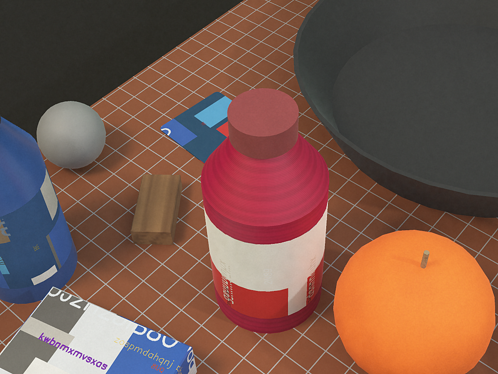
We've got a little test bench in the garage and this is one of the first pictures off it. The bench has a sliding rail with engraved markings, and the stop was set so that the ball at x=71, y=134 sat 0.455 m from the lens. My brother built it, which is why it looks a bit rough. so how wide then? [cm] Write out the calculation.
Depth = 45.5 cm, as given
Opposite edges: (36, 134), (105, 134)
Apparent size = 105 - 36 = 69 px
Focal length ≈ 700 px
Actual size = depth × apparent size / focal length = 45.5 × 69 / 700 = 4.5 cm
